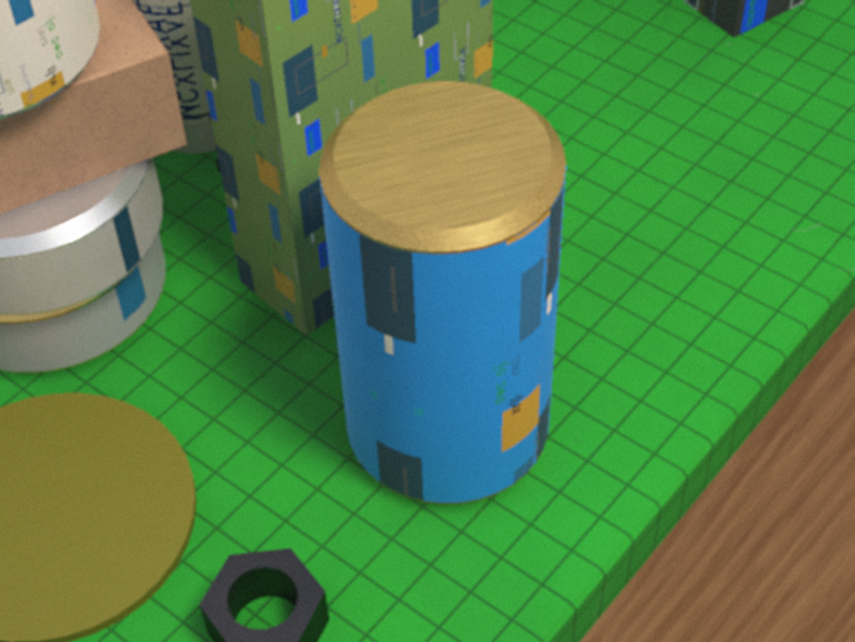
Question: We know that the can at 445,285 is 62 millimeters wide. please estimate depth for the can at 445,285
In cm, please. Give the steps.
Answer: Real span = 6.2 cm (from the question)
Endpoints: (333, 292), (556, 292)
Span in the image = 556 - 333 = 223 px
Focal length ≈ 1470 px
Depth = focal length * real span / span in the image = 1470 * 6.2 / 223 = 40.9 cm
